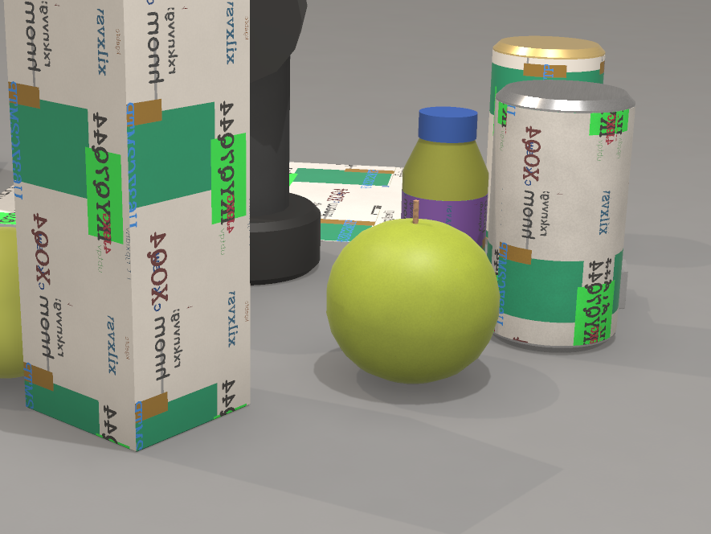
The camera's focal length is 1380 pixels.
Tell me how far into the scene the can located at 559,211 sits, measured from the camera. 639 mm.
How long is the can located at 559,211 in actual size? 130 mm, roughly.
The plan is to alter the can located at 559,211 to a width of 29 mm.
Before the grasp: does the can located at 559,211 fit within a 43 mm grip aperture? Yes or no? No
